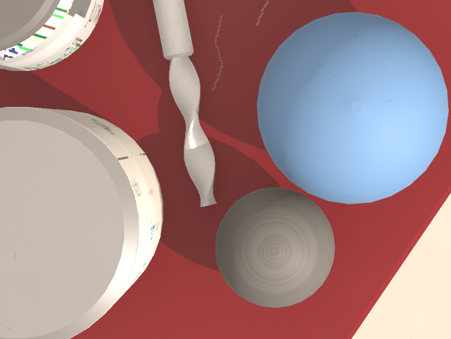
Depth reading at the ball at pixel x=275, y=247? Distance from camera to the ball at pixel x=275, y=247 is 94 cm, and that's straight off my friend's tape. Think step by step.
Distance ≈ 94.0 cm (from the question)
There's nothing to calculate: the depth is 94.0 cm.
